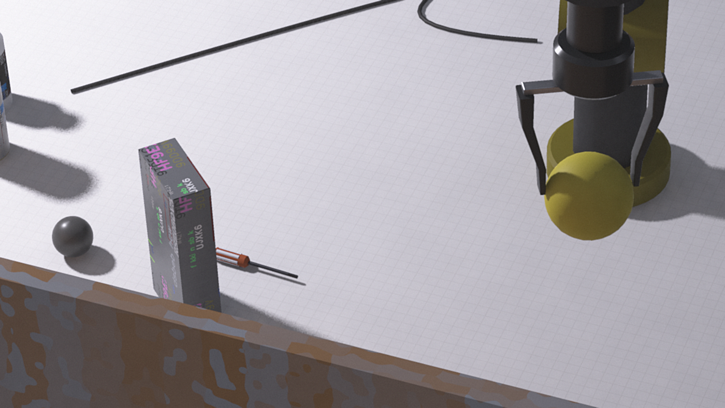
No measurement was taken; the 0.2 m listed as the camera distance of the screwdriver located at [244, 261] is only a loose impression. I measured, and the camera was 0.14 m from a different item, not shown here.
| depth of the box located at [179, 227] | 2.5 m |
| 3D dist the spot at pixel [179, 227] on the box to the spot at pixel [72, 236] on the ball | 0.2 m |
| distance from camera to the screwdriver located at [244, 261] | 2.7 m |
